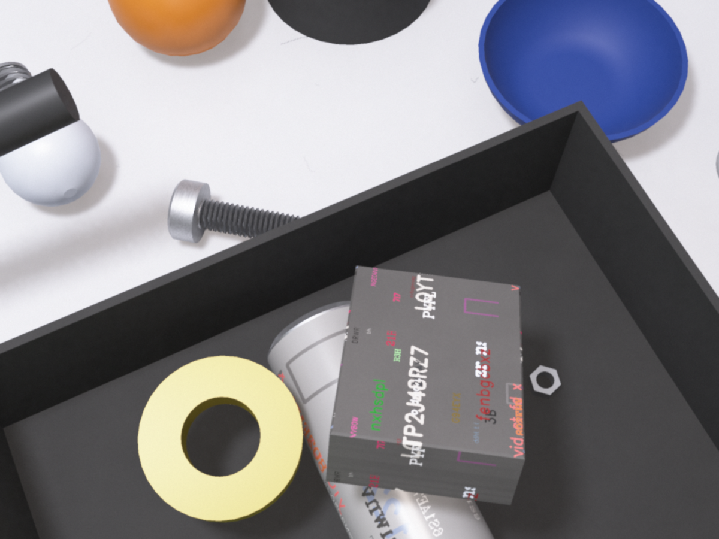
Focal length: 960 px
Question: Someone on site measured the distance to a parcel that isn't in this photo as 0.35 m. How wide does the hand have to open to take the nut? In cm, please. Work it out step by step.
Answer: Depth ≈ 44.3 cm
Edge pixels: (532, 394), (555, 370)
Apparent span = sqrt((555 - 532)^2 + (394 - 370)^2) = 33 px
Actual span = depth * apparent span / focal length = 44.3 * 33 / 960 = 1.5 cm
